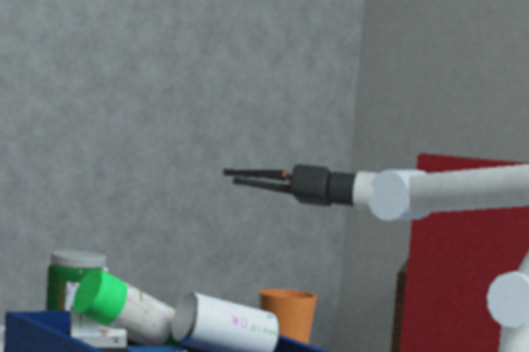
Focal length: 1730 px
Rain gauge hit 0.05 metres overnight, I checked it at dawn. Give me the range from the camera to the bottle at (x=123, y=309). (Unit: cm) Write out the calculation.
Physical size ≈ 5.2 cm
Endpoints: (122, 328), (141, 291)
Size in the image = √((141 - 122)² + (328 - 291)²) = 42 px
Depth = focal length · physical size / size in the image = 1730 · 5.2 / 42 = 214.2 cm
